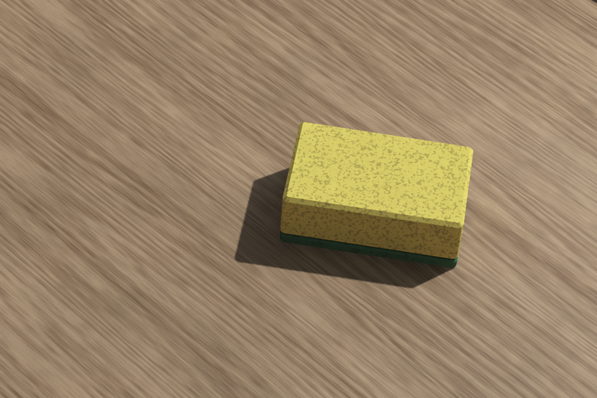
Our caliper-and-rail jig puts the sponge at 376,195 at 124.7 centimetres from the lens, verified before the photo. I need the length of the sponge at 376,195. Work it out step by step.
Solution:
Depth ≈ 124.7 cm (from the question)
Opposite edges: (286, 181), (465, 208)
Size in pixels = √((465 − 286)² + (208 − 181)²) = 181 px
Focal length ≈ 1900 px
True size = depth × size in pixels ÷ focal length = 124.7 × 181 ÷ 1900 = 11.9 cm
